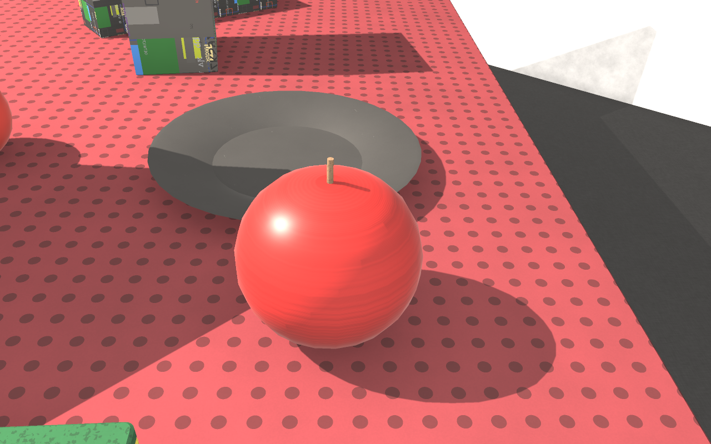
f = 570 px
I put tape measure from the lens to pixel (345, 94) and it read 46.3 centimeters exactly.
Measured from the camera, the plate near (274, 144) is 38.2 centimeters away.
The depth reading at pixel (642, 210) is 157.8 centimeters.
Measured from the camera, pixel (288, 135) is 39.3 centimeters away.
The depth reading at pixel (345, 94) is 46.3 centimeters.
